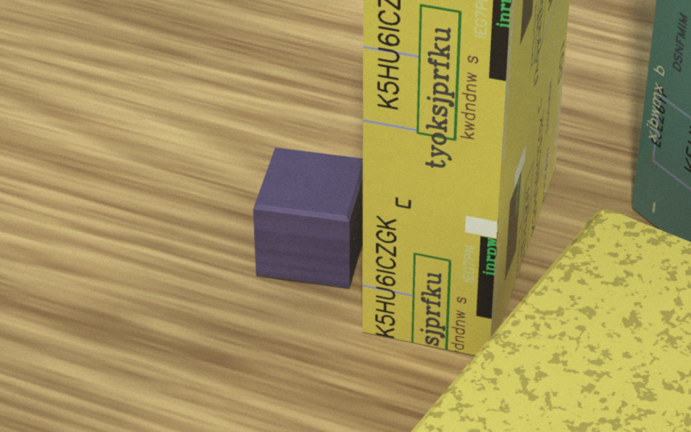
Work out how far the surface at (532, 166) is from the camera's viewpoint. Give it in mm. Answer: 580
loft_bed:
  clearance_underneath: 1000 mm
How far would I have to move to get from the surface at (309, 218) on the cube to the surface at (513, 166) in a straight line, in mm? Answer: 64
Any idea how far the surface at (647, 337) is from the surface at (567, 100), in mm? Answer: 147
